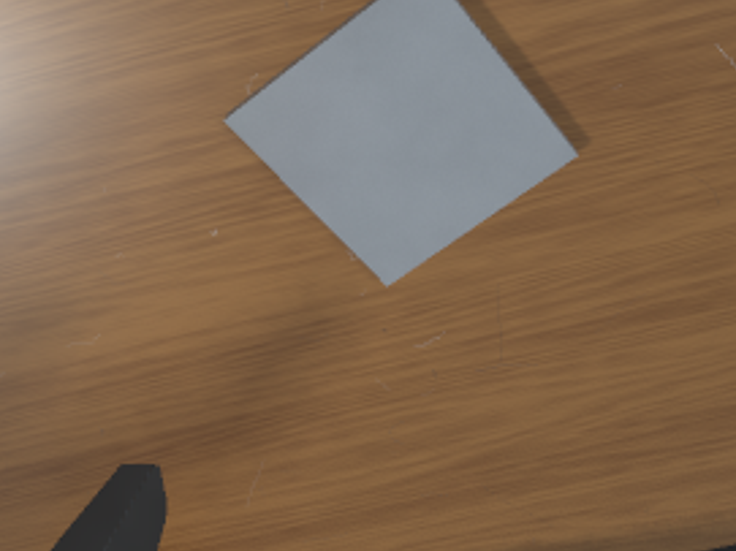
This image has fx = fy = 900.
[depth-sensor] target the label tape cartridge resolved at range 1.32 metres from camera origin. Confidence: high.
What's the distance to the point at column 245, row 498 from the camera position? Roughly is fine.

0.36 metres from the camera.

